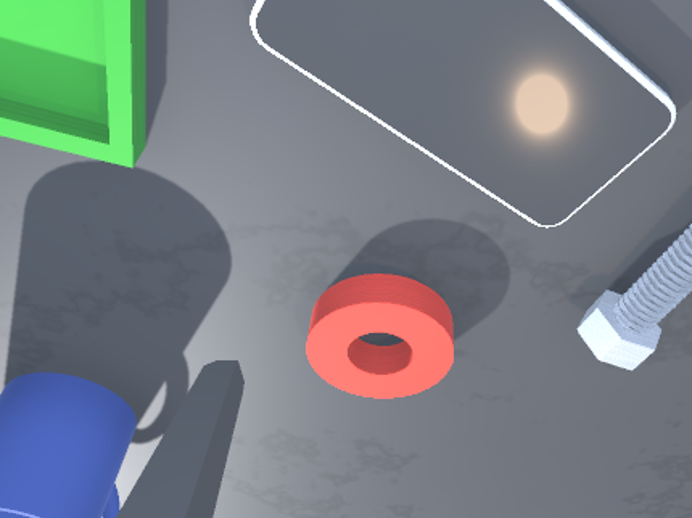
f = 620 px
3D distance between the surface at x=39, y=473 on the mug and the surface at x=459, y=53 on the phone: 11 inches.
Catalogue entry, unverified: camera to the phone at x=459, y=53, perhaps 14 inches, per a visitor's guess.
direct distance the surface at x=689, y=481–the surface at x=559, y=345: 7 inches.
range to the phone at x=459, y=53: 8 inches.
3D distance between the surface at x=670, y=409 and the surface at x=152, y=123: 12 inches.
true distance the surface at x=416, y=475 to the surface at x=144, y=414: 7 inches.
